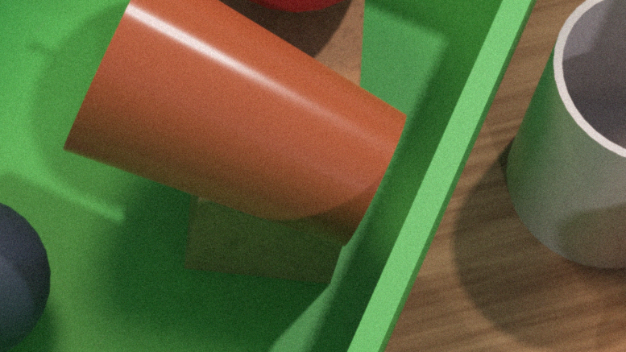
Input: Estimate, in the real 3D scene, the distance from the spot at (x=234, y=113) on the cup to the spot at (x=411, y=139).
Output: 149 millimeters
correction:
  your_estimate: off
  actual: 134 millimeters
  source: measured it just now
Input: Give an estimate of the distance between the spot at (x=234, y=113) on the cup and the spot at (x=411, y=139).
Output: 134 millimeters
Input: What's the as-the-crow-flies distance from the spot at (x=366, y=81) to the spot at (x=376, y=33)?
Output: 19 millimeters
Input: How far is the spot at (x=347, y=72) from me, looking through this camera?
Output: 833 millimeters
